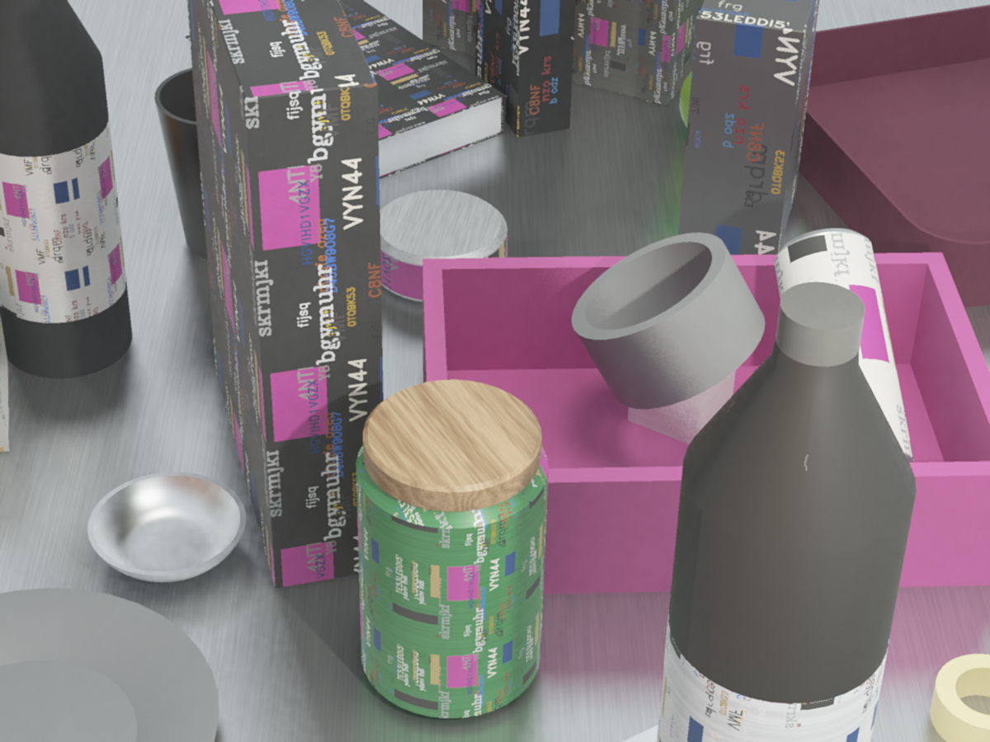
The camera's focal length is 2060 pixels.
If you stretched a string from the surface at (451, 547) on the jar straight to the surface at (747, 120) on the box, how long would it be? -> Approximately 44.6 cm
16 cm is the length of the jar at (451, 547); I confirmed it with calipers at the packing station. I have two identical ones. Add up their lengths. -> 32 cm
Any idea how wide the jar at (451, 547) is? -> Approximately 8.4 cm
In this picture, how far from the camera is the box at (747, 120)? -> Approximately 124.1 cm
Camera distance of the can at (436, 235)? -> Approximately 125 cm
